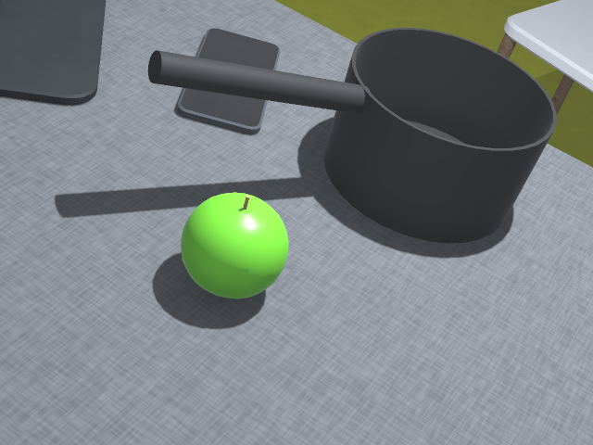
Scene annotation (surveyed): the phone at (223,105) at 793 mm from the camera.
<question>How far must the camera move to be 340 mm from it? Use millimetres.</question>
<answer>453 mm.</answer>
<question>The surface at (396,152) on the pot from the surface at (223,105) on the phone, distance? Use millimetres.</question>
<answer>176 mm.</answer>
